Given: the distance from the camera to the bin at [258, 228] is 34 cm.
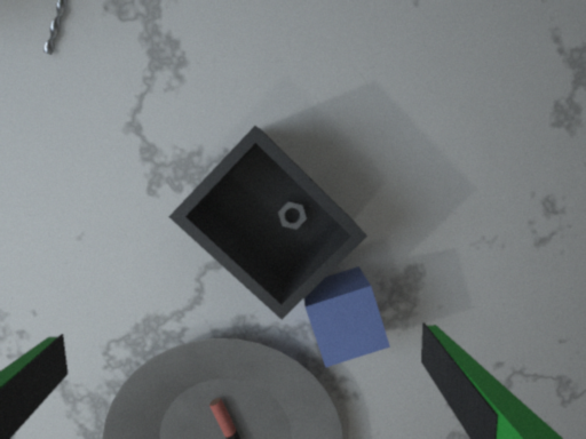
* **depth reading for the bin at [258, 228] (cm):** 34
